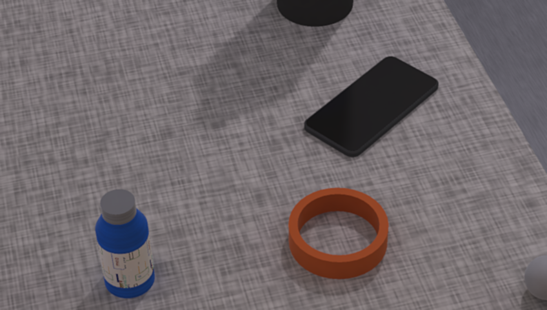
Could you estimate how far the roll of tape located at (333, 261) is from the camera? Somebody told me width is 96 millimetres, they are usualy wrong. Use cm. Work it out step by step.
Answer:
Actual size ≈ 9.1 cm
Opposite edges: (288, 233), (387, 233)
Size in the image = 387 - 288 = 99 px
Focal length ≈ 1240 px
Distance from the camera = focal length * actual size / size in the image = 1240 * 9.1 / 99 = 114.0 cm
